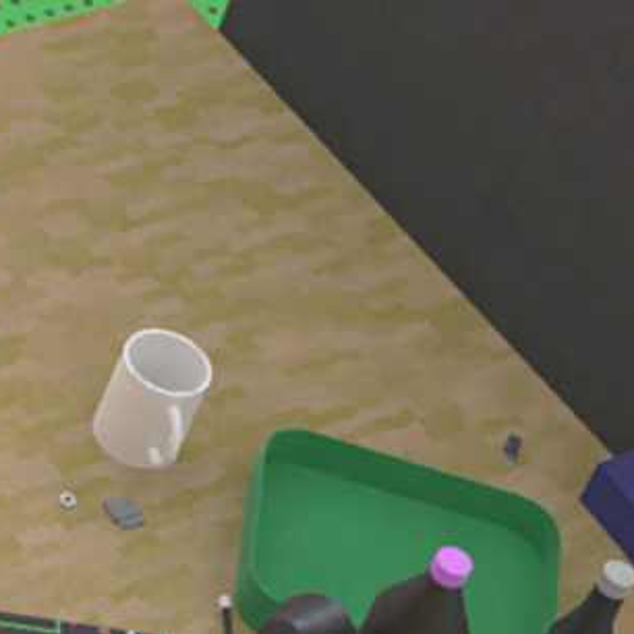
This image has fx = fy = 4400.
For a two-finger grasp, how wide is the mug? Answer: 8cm.
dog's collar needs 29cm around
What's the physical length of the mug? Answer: 12cm.
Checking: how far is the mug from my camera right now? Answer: 396cm.
